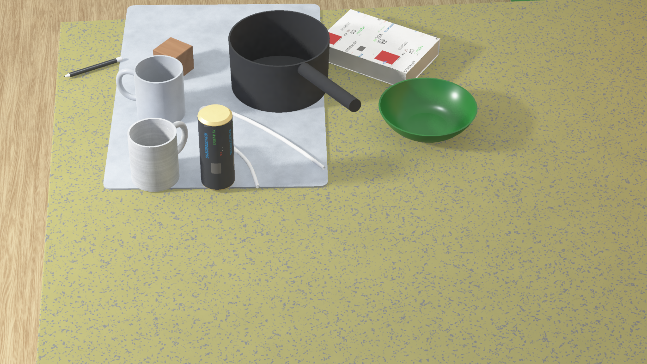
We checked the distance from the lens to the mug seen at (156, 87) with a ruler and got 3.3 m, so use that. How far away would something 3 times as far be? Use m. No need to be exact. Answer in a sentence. That would be 9.9 m.
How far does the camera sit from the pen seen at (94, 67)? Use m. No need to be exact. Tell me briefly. 3.5 m from the camera.
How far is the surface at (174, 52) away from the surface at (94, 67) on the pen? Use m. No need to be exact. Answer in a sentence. It comes to 0.2 m.
